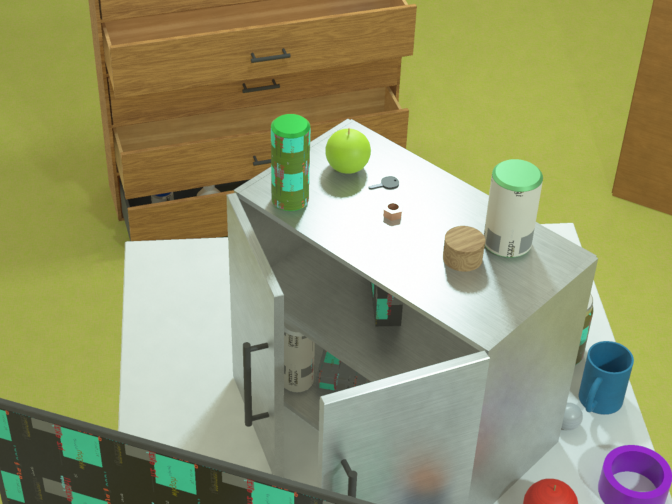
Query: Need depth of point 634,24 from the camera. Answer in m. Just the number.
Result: 4.47
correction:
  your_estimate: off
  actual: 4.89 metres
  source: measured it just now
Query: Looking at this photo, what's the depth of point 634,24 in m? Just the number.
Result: 4.89
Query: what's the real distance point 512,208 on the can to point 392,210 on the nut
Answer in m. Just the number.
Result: 0.22
